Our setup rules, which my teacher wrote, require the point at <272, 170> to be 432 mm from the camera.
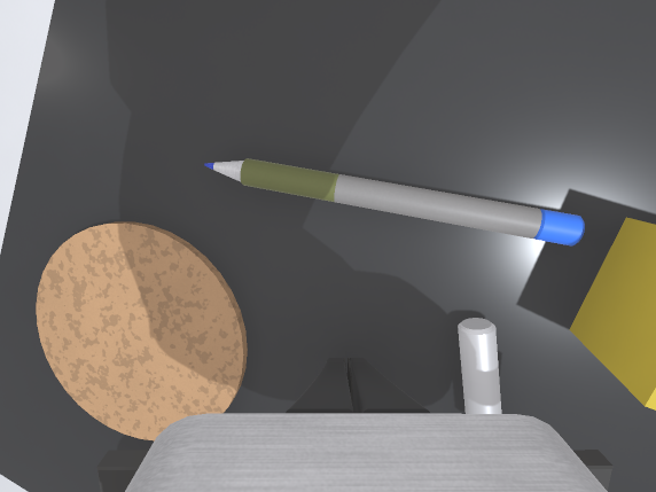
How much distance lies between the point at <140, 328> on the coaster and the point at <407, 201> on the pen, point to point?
124 mm.
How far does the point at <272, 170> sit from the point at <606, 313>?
114 mm.
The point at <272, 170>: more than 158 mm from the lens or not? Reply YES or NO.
NO.
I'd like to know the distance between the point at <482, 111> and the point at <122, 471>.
142 mm.
